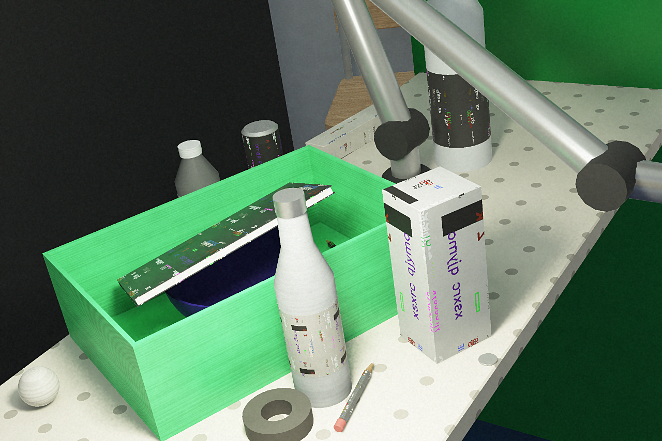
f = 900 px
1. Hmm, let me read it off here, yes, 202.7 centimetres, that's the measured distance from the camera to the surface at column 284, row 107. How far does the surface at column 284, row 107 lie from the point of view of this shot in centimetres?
202.7 centimetres
